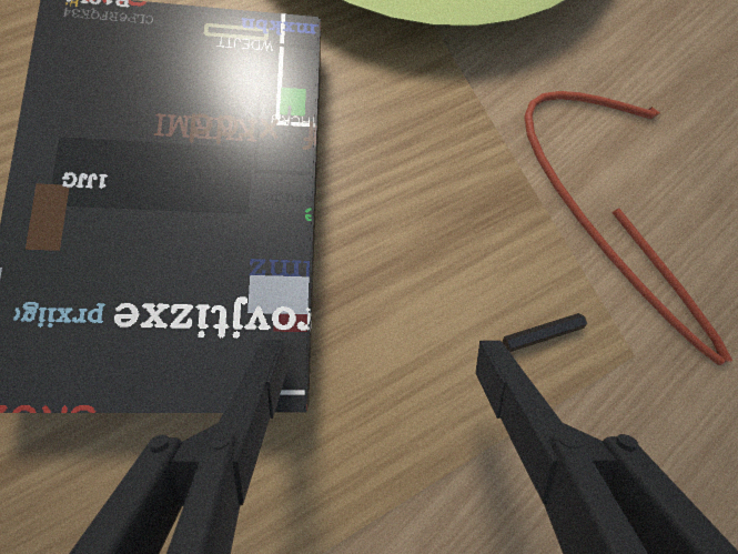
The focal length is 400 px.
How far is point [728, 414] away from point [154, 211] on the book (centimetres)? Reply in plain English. About 29.9 centimetres apart.
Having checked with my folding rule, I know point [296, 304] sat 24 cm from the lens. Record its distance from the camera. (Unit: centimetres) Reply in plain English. Depth: 24 centimetres.
